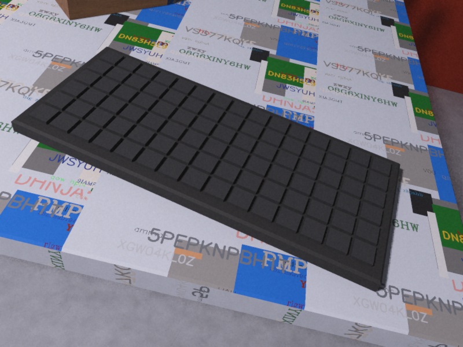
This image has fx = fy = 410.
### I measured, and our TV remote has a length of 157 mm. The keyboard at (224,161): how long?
I'd say 298 mm.

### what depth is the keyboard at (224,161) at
327 mm from the camera.

